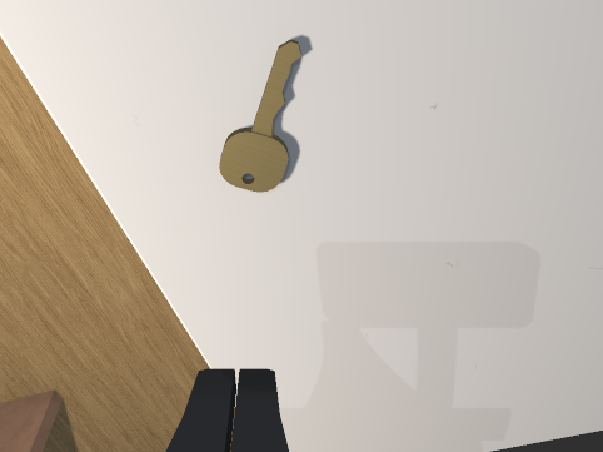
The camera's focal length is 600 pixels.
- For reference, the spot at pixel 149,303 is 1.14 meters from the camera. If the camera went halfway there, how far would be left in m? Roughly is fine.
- That would be 0.57 meters.
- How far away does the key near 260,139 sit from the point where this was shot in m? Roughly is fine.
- The camera is 0.18 meters from the key near 260,139.
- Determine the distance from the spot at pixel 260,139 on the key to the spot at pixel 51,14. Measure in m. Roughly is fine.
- It comes to 0.06 meters.
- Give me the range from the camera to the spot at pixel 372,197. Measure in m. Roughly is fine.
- The camera is 0.19 meters from the spot at pixel 372,197.
